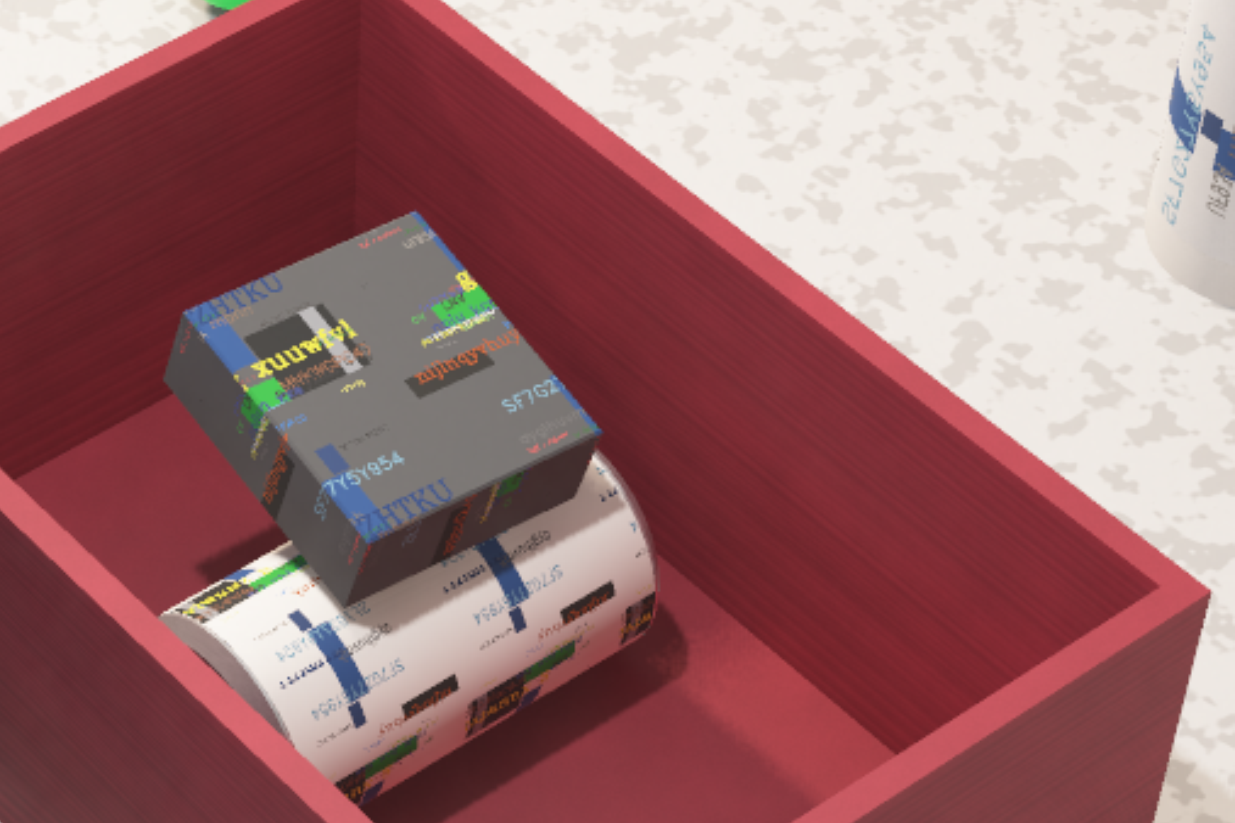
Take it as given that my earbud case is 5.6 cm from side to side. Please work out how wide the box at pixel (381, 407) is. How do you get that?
Distance from the camera: about 103.0 cm
Opposite edges: (258, 500), (497, 311)
Size in pixels = sqrt((497 - 258)^2 + (500 - 311)^2) = 305 px
Focal length: about 4200 px
True size = distance from the camera * size in pixels / focal length = 103.0 * 305 / 4200 = 7.5 cm
